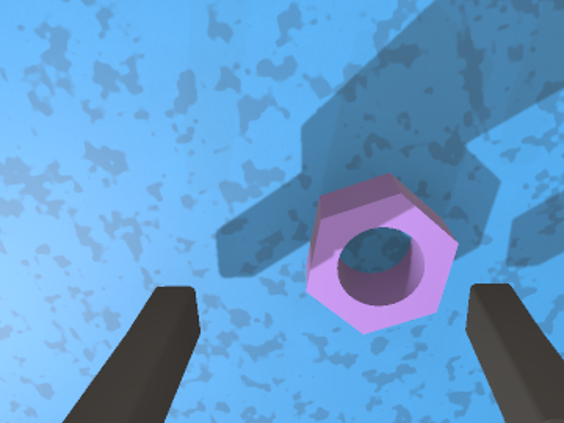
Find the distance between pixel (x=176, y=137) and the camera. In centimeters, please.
about 12.1 cm
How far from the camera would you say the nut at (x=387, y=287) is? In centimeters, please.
about 12.2 cm
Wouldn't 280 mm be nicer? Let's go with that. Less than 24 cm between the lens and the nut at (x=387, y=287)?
yep
